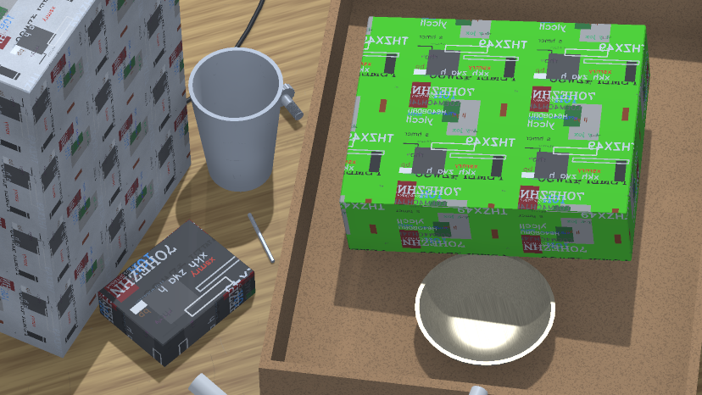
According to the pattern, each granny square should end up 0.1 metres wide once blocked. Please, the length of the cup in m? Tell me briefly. The longest visible dimension of the cup is 0.11 metres.
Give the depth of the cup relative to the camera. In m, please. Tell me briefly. The cup is at a depth of 2.74 metres.
